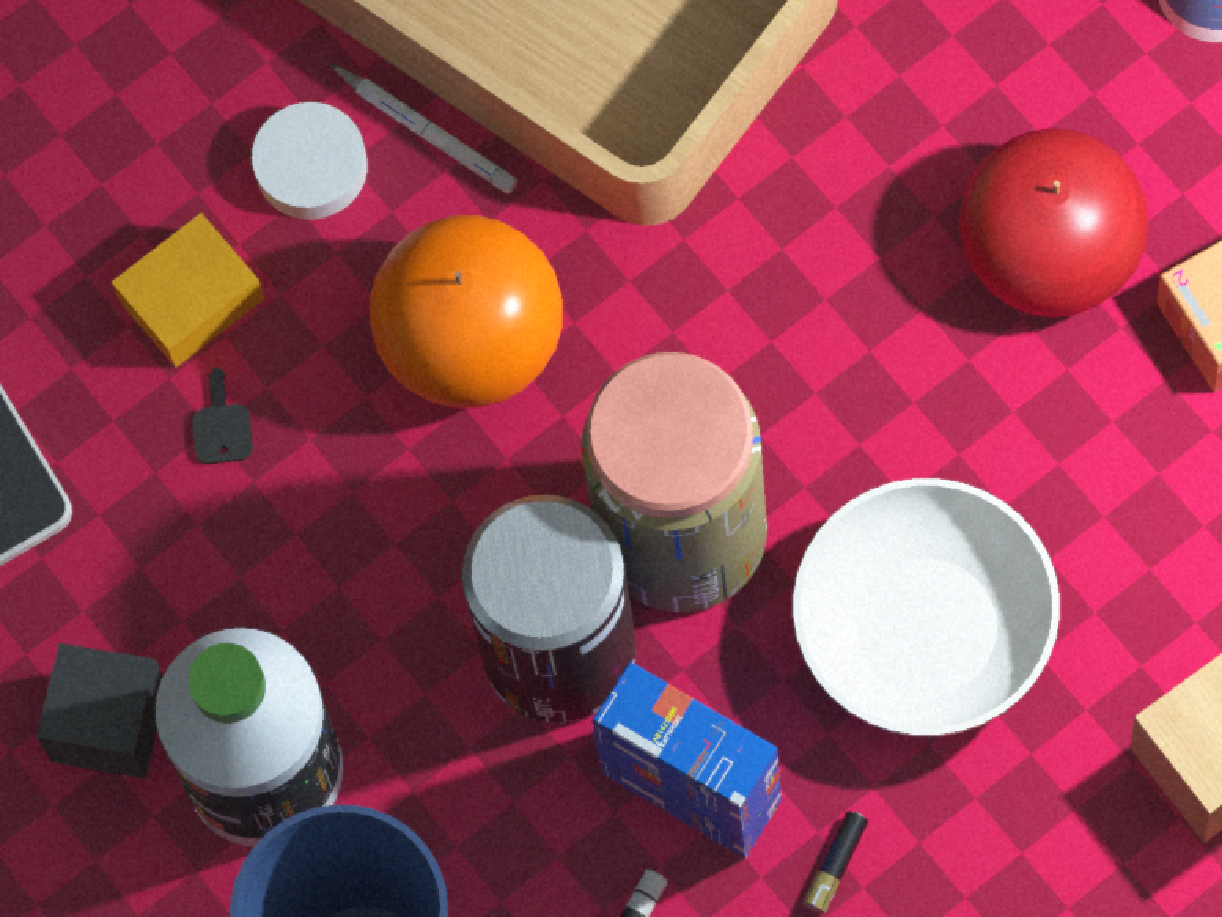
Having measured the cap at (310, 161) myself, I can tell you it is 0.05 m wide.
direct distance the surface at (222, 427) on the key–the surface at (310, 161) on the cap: 0.13 m
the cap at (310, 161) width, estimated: 0.05 m
